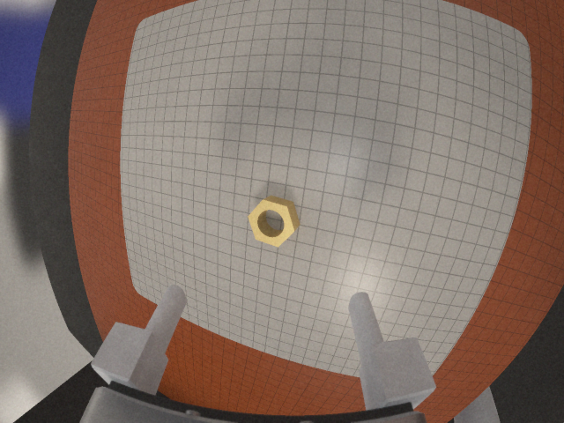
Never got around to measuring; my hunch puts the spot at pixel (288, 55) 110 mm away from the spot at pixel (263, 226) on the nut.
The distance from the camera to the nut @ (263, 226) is 187 mm.
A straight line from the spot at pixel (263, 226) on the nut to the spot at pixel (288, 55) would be 134 mm long.
